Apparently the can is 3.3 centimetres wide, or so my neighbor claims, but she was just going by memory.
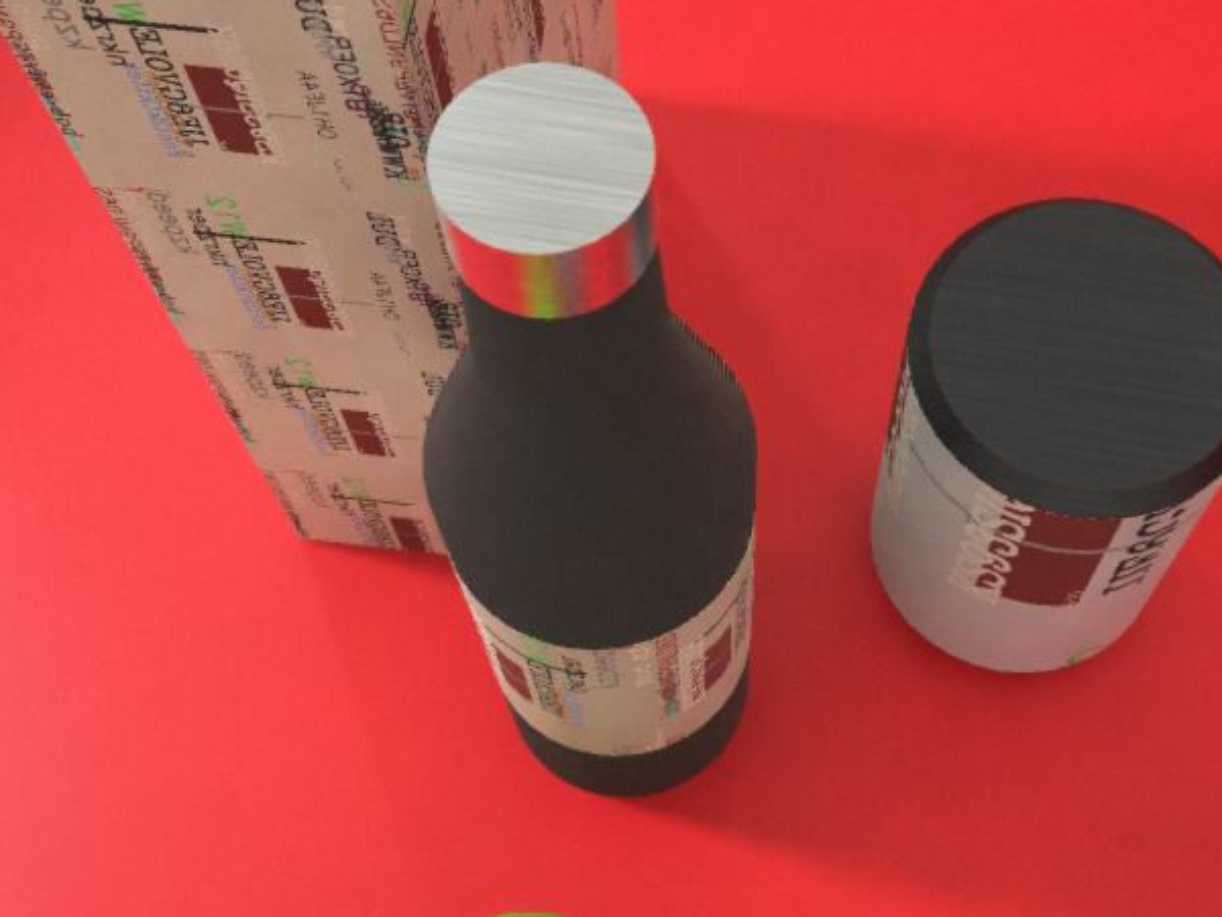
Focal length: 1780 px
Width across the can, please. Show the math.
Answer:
Distance from the camera ≈ 36.5 cm
Opposite edges: (905, 340), (1194, 524)
Size in pixels = √((1194 − 905)² + (524 − 340)²) = 343 px
Real size = distance from the camera × size in pixels / focal length = 36.5 × 343 / 1780 = 7.0 cm
